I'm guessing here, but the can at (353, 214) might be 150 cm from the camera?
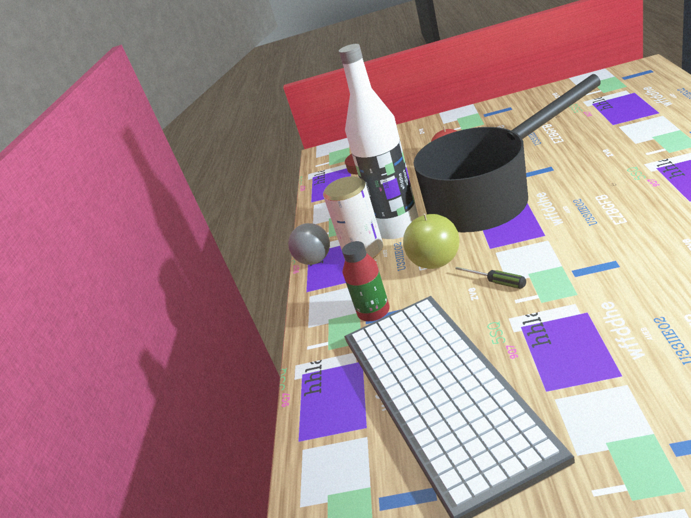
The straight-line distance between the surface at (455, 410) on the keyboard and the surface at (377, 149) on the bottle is 40.9 cm.
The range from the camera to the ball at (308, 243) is 94.4 cm.
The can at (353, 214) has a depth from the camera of 90.1 cm.
